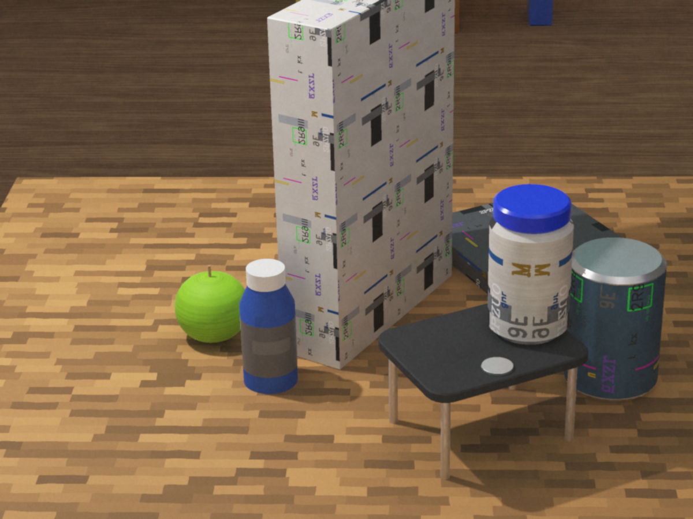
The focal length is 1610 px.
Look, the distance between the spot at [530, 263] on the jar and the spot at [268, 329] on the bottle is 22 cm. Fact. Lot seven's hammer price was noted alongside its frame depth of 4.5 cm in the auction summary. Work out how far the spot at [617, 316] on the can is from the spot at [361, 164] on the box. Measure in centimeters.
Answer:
approx. 22.7 cm
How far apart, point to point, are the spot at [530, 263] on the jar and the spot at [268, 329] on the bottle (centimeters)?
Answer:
22 cm
